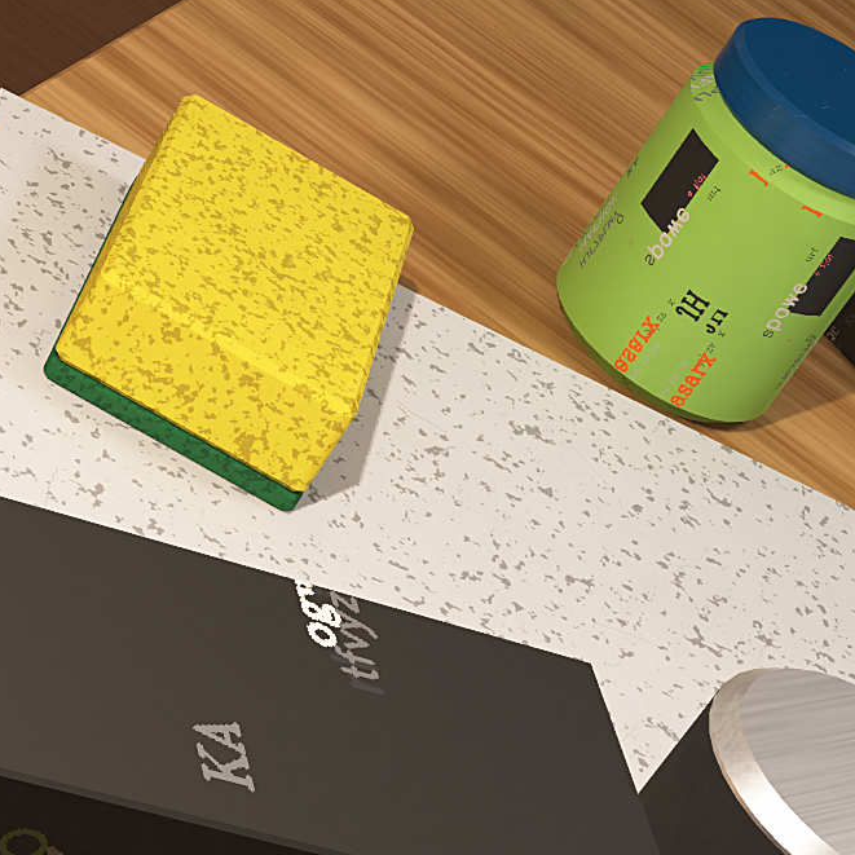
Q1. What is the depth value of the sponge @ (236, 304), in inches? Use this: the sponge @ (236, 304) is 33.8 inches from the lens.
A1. 33.8 inches

